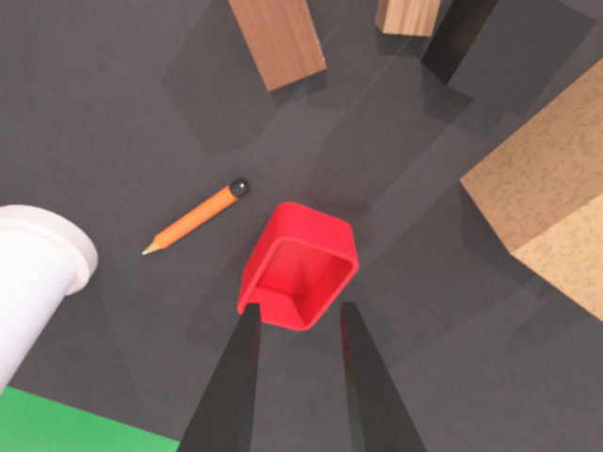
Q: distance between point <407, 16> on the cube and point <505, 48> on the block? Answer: Approx. 4.9 centimeters.
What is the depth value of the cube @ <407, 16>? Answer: Approx. 17.5 centimeters.
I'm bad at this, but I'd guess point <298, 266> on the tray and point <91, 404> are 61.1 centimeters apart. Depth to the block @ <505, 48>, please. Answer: Approx. 16.5 centimeters.
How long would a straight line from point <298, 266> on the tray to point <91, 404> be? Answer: Approx. 40 centimeters.
